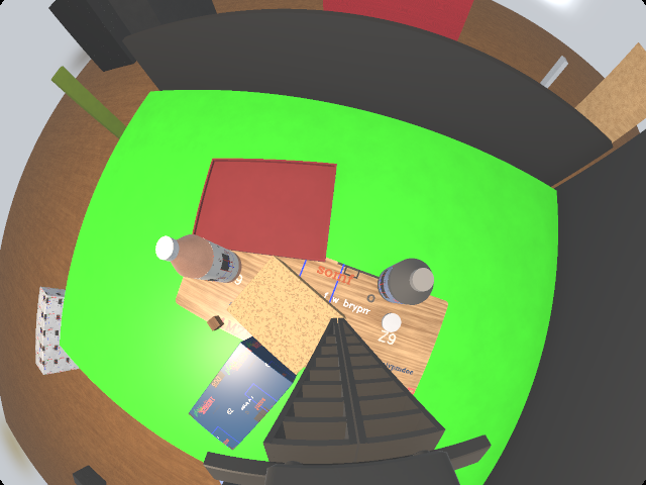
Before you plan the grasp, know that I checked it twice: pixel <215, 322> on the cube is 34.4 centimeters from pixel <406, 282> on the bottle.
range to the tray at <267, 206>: 48.3 centimeters
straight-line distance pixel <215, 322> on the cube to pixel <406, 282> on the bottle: 34.4 centimeters
